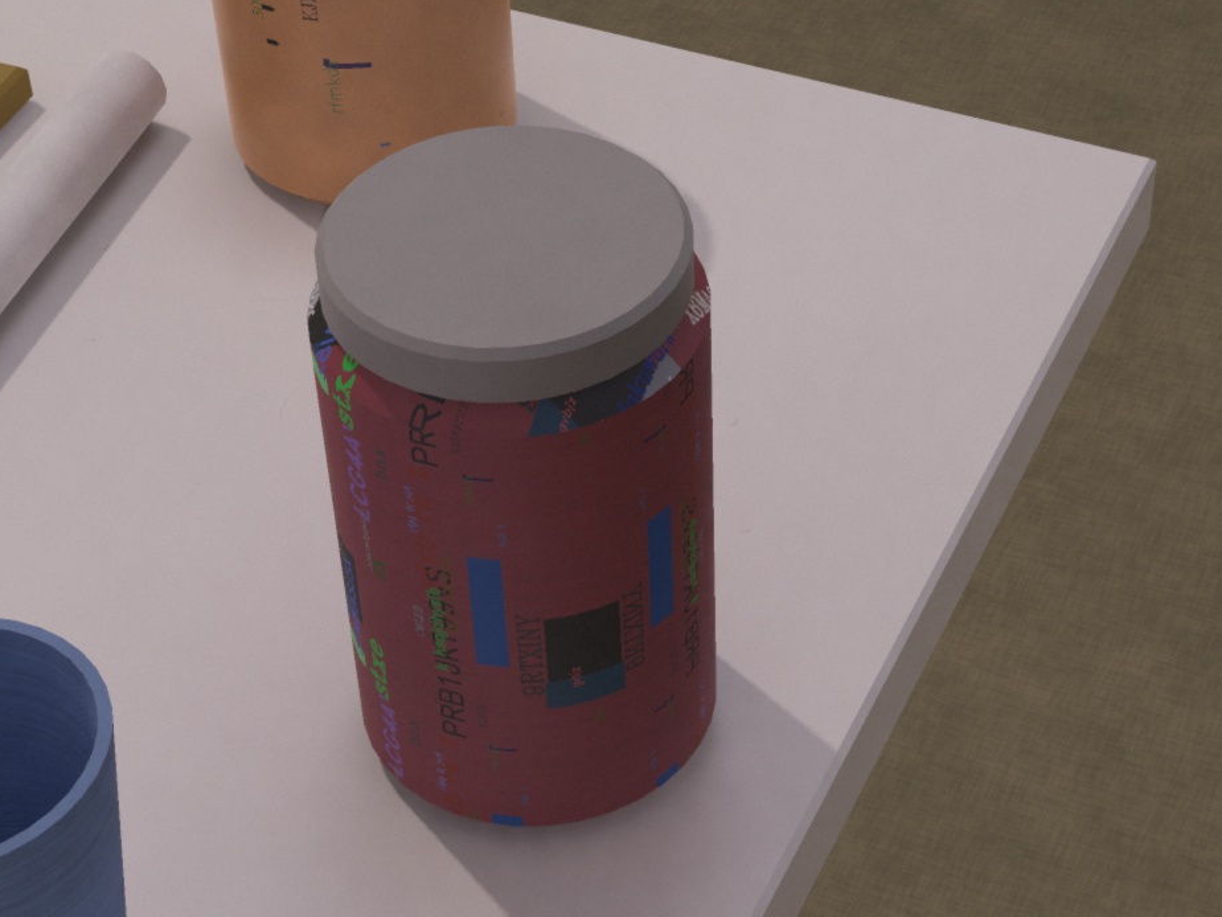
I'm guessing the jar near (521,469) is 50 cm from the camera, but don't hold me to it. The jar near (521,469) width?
roughly 8.5 cm
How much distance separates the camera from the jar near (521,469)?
roughly 58 cm
